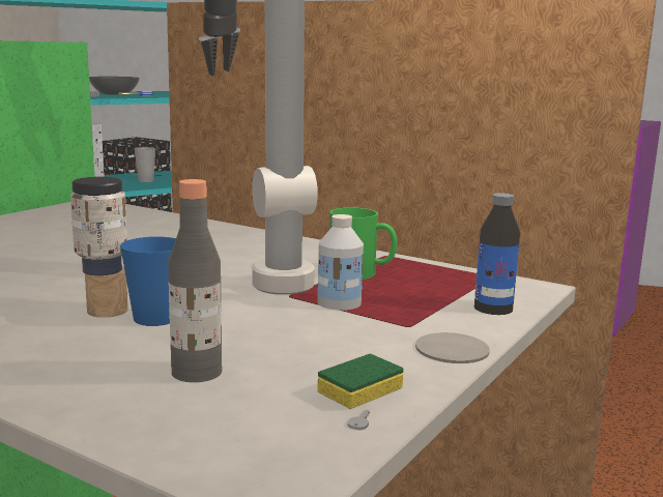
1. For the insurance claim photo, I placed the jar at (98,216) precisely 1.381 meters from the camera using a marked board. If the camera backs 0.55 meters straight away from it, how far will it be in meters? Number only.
1.931
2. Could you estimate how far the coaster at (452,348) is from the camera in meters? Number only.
1.331
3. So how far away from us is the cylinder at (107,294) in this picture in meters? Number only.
1.434
